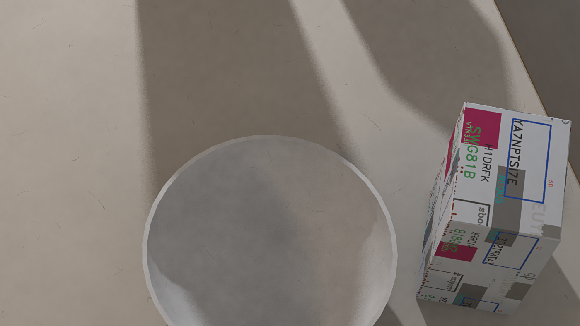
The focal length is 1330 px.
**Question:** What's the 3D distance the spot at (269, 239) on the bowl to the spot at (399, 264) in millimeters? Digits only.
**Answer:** 89

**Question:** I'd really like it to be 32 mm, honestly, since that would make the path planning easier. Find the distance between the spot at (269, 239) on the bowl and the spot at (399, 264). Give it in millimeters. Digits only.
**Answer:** 89

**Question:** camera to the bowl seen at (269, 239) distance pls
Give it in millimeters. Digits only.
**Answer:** 890

